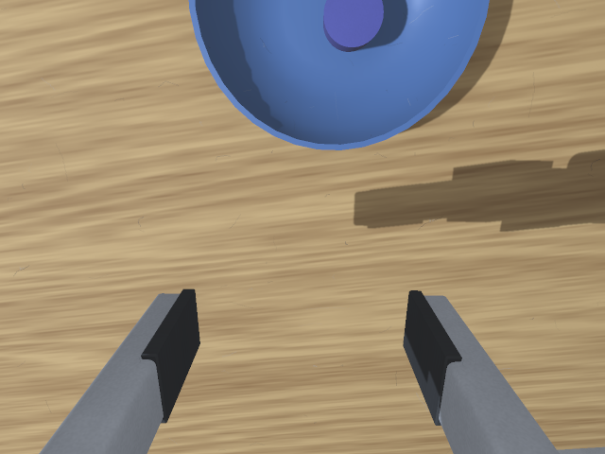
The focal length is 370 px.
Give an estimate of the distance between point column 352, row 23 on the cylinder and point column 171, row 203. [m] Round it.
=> 0.15 m
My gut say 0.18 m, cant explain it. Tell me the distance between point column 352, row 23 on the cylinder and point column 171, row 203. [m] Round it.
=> 0.15 m
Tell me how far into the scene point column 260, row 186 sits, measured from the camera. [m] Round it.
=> 0.24 m
